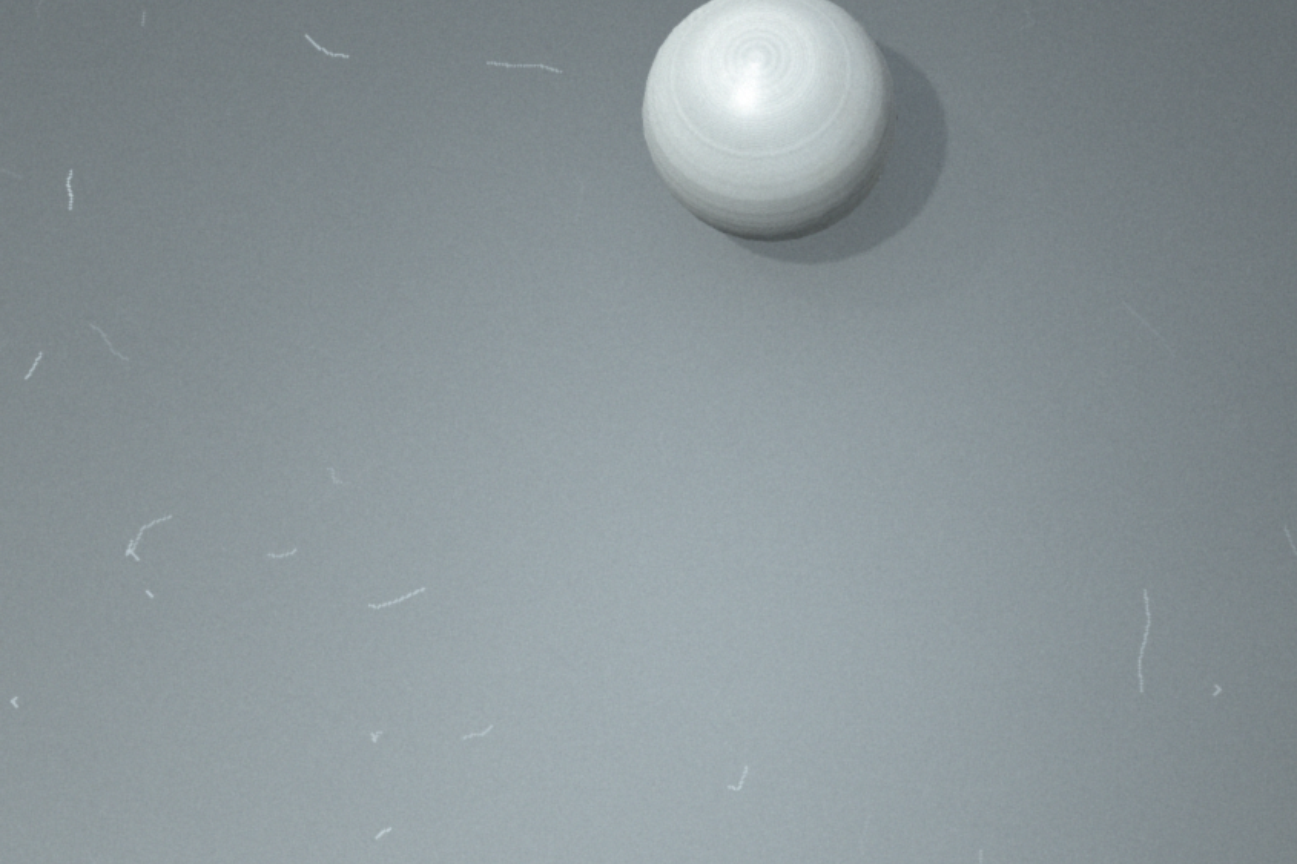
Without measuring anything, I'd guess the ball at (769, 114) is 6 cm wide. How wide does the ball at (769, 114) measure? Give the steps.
Distance from the camera ≈ 91.9 cm
Opposite edges: (680, 24), (859, 203)
Span in pixels = √((859 − 680)² + (203 − 24)²) = 253 px
Focal length ≈ 3560 px
Physical span = distance from the camera × span in pixels ÷ focal length = 91.9 × 253 ÷ 3560 = 6.5 cm
